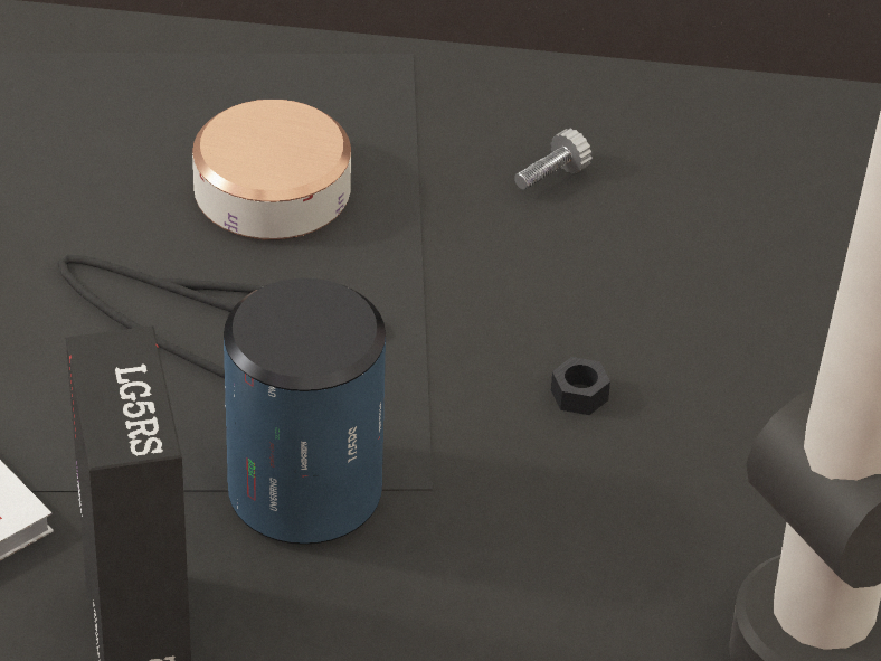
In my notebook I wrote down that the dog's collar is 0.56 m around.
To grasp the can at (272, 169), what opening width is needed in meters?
~0.08 m

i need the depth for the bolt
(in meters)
~1.47 m

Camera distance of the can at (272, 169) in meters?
~1.42 m

